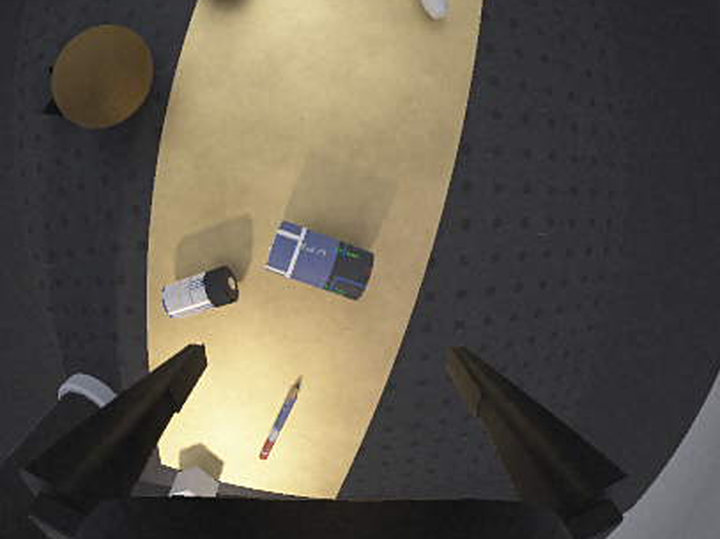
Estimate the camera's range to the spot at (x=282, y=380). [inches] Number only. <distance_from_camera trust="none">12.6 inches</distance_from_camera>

9.7

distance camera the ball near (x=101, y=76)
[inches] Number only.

4.4

